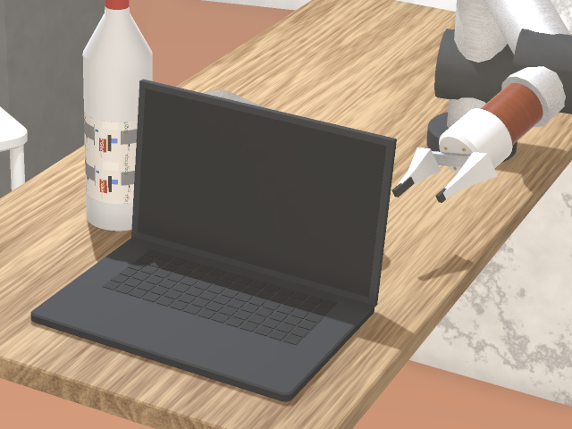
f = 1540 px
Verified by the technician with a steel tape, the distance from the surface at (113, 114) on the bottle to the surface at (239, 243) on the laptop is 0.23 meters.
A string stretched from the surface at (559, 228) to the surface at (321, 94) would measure 0.69 meters.
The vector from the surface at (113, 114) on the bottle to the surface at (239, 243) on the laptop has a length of 0.23 meters.
